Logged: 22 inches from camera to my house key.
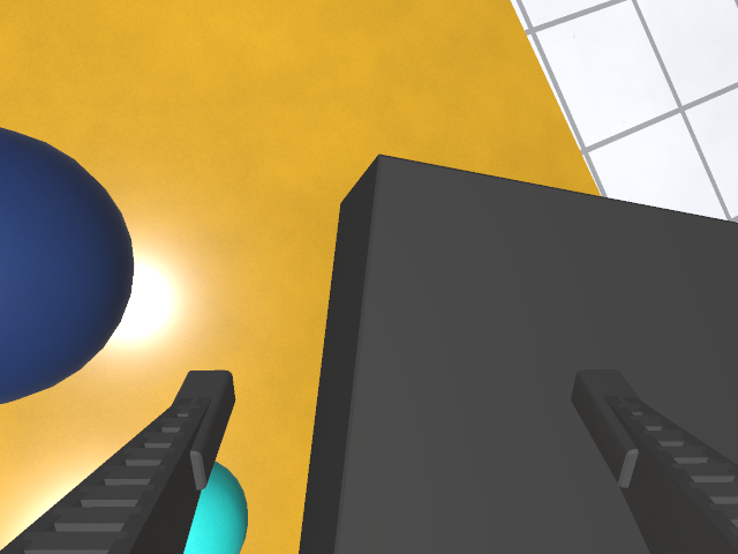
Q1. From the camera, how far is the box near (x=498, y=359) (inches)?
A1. 5.7 inches.

